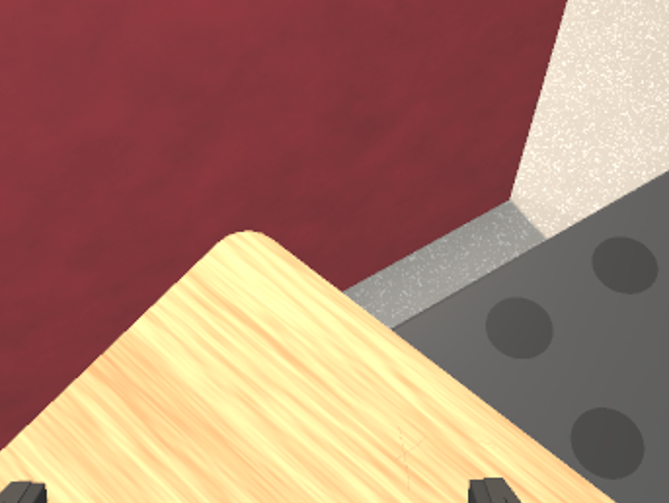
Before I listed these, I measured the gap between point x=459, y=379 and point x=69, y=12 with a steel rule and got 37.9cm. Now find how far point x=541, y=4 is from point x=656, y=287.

57.8cm.

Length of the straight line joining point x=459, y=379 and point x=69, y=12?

37.9cm.

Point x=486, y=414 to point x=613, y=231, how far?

9.9cm.

